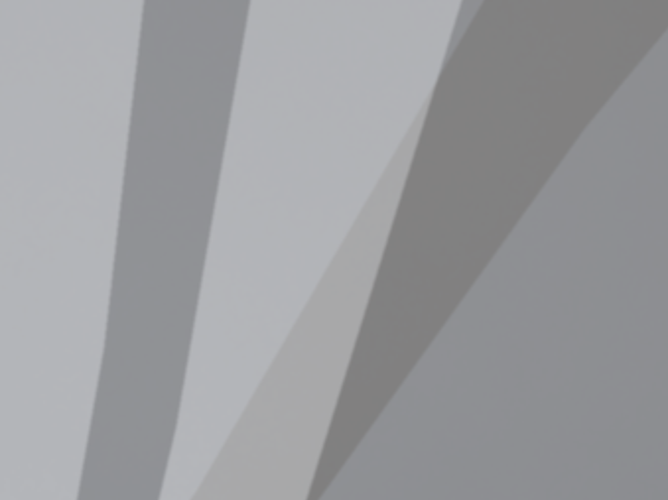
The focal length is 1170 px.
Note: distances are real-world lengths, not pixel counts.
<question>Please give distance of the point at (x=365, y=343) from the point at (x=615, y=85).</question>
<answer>about 3.9 centimeters</answer>
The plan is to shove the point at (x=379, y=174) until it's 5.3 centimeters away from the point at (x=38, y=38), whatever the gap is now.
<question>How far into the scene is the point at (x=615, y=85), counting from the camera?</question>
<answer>about 12.4 centimeters</answer>
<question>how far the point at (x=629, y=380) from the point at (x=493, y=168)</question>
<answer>about 2.8 centimeters</answer>
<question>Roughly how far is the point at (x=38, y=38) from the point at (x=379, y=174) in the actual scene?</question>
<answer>about 3.7 centimeters</answer>
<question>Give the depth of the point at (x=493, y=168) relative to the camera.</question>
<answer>about 12.4 centimeters</answer>
